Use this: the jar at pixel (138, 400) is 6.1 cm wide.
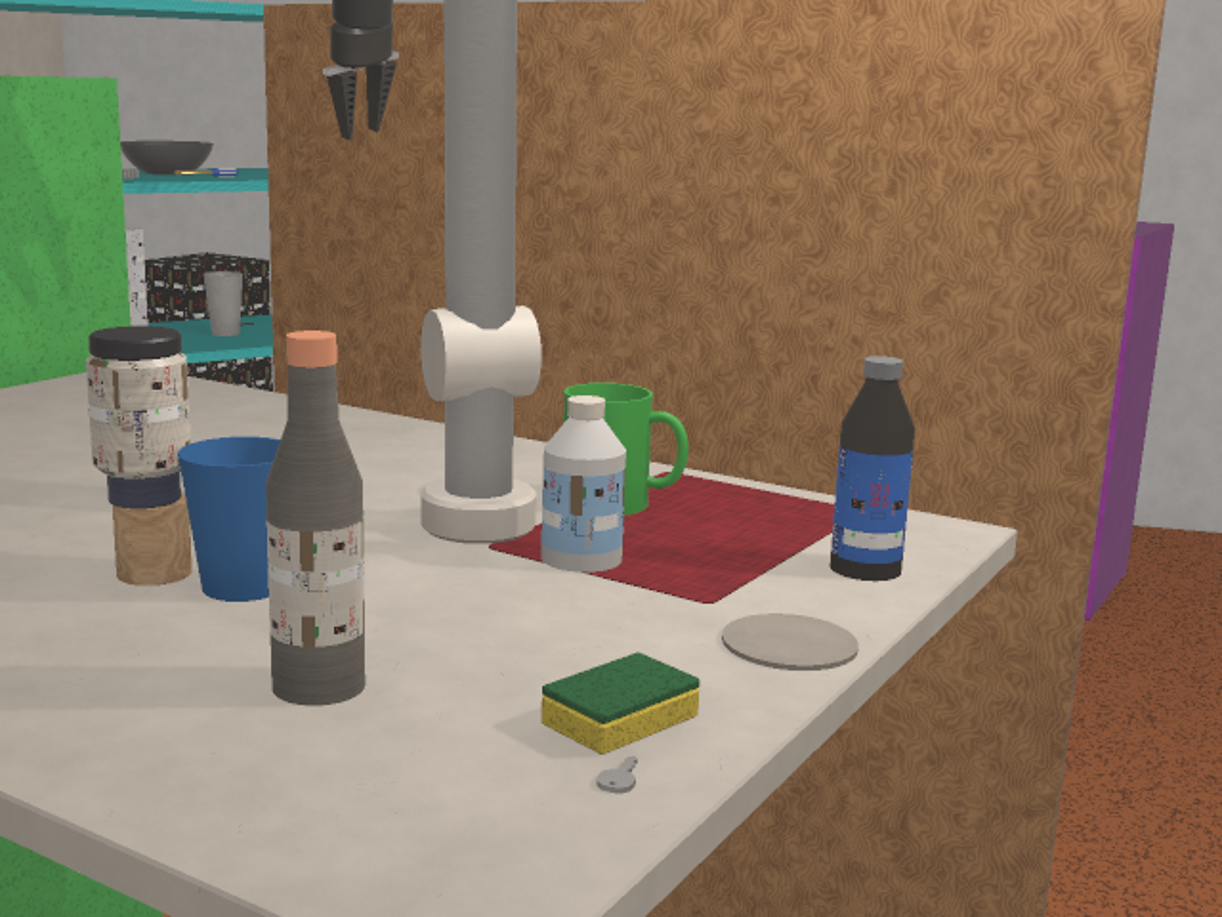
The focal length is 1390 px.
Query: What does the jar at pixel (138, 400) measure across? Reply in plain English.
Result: 6.1 cm
